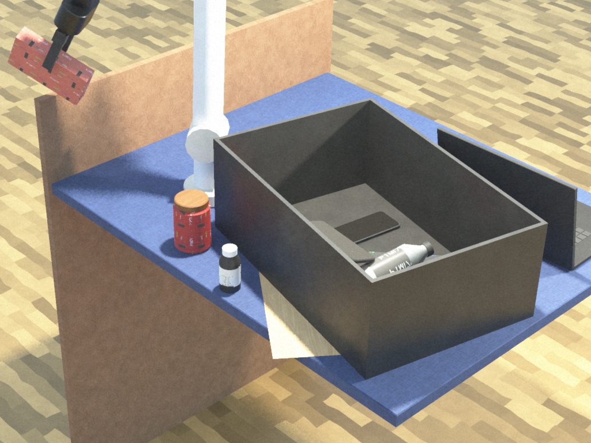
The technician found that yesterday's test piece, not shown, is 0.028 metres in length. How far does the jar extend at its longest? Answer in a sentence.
Along its longest axis, the jar measures 0.14 metres.
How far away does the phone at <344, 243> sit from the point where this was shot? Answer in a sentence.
The z-distance from the camera to the phone at <344, 243> is 2.4 metres.
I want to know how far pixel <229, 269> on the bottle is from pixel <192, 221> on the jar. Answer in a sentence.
The segment joining pixel <229, 269> on the bottle and pixel <192, 221> on the jar has a length of 0.16 metres.
